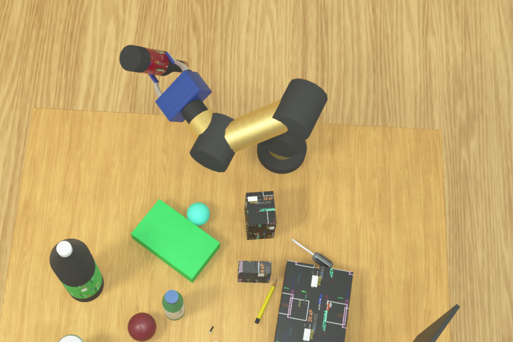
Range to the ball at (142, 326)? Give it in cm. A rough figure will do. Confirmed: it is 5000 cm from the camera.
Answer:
It looks closer to 190 cm, so I'd double-check that 5000 cm.
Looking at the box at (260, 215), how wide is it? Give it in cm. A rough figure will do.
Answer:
Roughly 7 cm.
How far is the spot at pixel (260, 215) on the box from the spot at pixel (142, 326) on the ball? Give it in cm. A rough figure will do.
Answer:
Roughly 37 cm.
